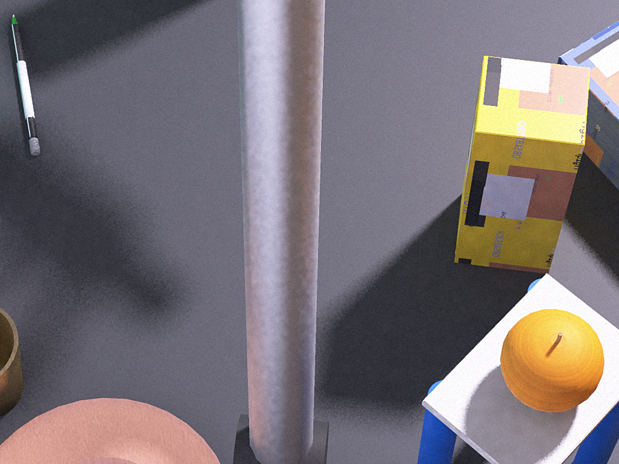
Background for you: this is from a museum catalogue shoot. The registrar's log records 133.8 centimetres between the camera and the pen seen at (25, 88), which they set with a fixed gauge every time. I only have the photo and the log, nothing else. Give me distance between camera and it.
133.8 centimetres from the camera.
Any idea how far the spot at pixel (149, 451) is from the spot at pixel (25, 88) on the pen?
I get 34.7 centimetres.
